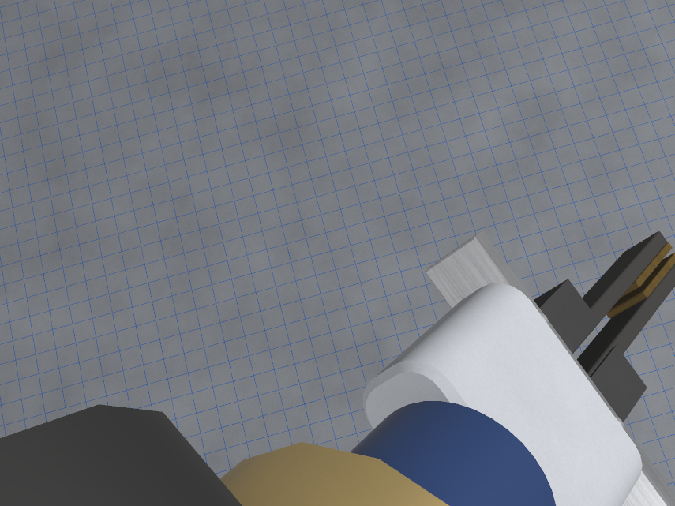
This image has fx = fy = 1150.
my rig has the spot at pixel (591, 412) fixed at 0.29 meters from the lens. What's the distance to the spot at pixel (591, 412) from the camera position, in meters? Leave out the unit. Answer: 0.29
